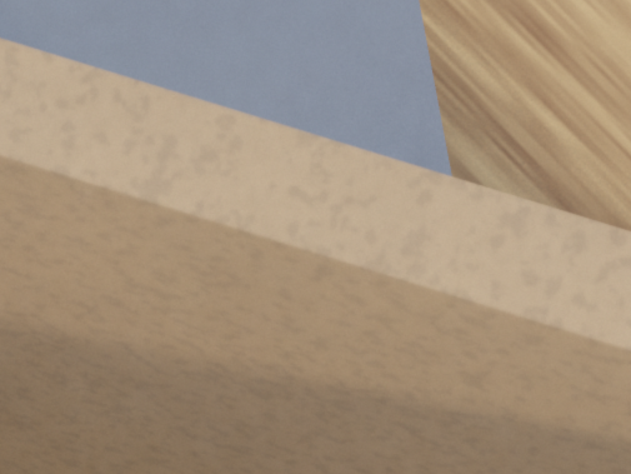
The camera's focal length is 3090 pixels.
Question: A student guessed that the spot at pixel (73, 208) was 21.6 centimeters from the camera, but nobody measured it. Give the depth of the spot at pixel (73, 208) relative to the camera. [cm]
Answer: 23.2 centimeters.

